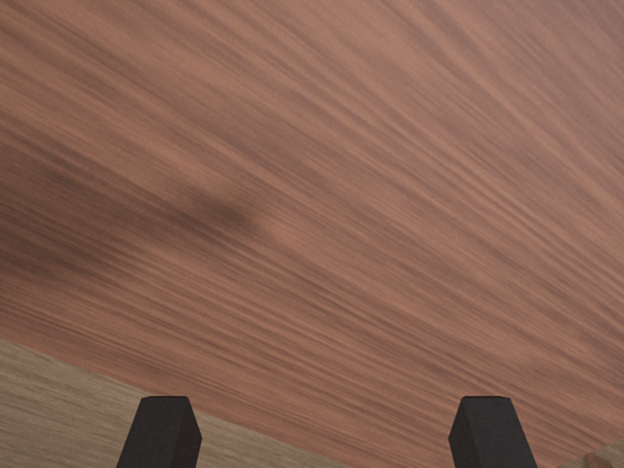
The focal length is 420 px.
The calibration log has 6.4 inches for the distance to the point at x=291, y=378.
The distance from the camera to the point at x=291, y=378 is 6.4 inches.
